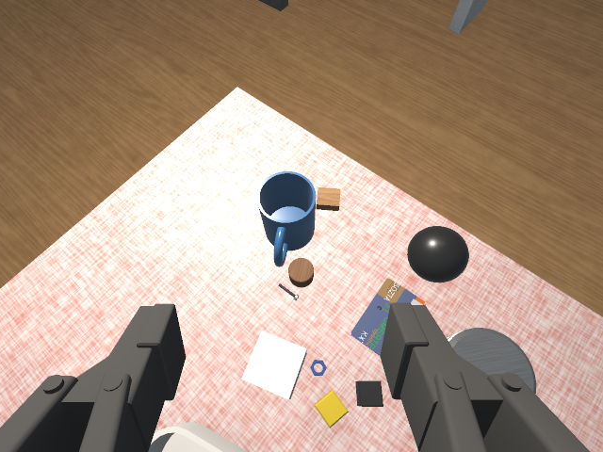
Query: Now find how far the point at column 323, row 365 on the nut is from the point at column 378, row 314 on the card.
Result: 8.9 cm.
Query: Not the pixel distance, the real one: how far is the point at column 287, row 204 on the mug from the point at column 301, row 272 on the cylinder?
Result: 10.5 cm.
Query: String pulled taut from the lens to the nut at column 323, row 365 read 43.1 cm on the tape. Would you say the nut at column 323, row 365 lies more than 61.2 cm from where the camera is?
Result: No.
